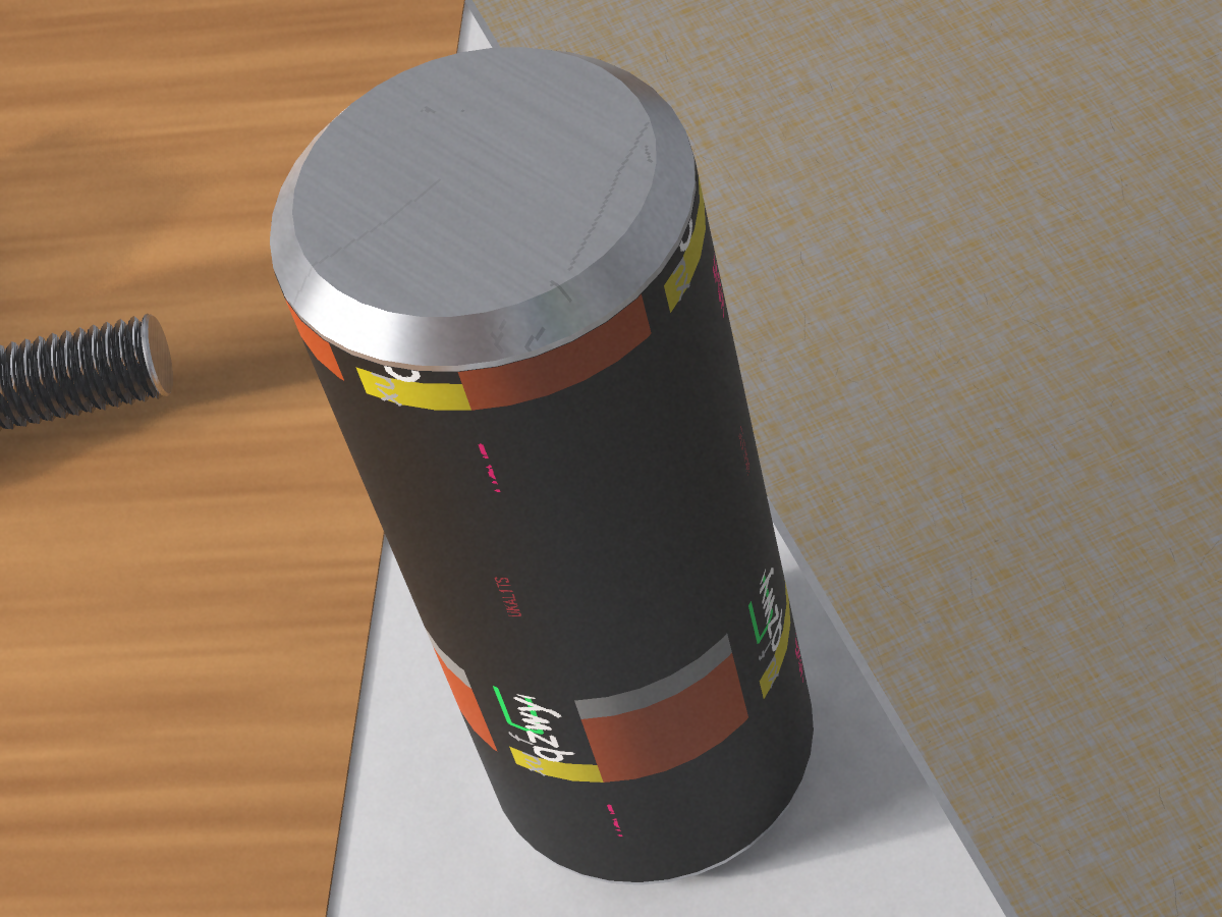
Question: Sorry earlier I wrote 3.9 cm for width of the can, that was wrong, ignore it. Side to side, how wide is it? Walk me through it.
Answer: Distance from the camera ~ 32.0 cm
Endpoints: (389, 541), (743, 390)
Apparent size = sqrt((743 - 389)**2 + (541 - 390)**2) = 385 px
Focal length ~ 2420 px
Actual size = distance from the camera * apparent size / focal length = 32.0 * 385 / 2420 = 5.1 cm
